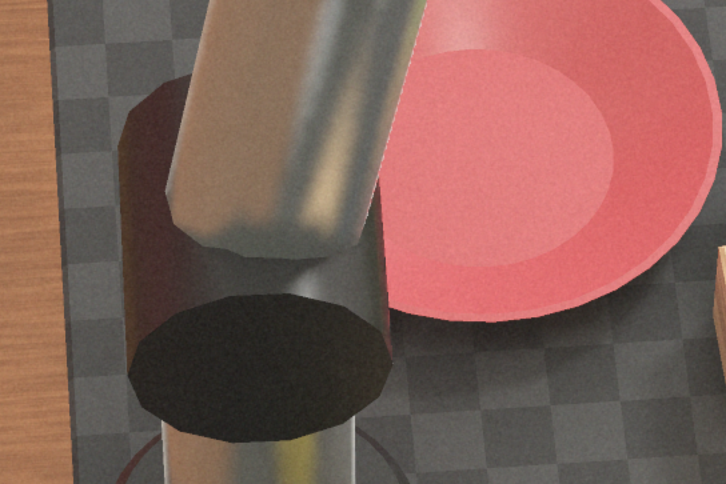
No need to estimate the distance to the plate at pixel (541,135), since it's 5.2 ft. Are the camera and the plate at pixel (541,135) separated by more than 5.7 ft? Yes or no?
no

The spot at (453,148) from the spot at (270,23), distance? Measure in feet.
1 ft

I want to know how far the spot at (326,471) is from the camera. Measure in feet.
4.7 ft

